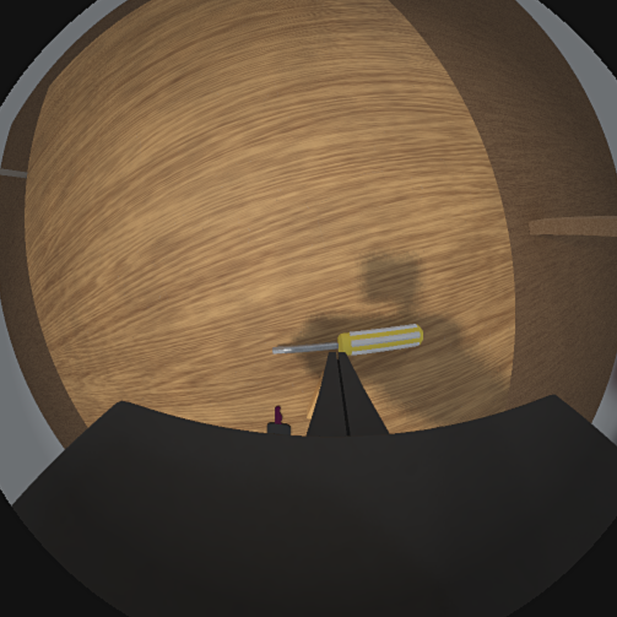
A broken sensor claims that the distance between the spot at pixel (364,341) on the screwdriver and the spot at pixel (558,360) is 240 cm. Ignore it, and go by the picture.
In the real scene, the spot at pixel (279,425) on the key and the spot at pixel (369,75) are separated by 36.8 cm, point to point.
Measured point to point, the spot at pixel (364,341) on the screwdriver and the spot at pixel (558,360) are 234.4 cm apart.
